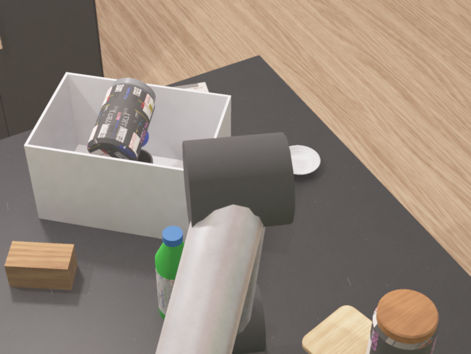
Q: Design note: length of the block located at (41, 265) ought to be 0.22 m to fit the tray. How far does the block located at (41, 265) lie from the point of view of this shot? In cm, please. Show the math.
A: True size: about 11.4 cm
Edge pixels: (5, 263), (76, 267)
Size in pixels = sqrt((76 - 5)^2 + (267 - 263)^2) = 71 px
Focal length: about 910 px
Depth = focal length * true size / size in pixels = 910 * 11.4 / 71 = 146.1 cm
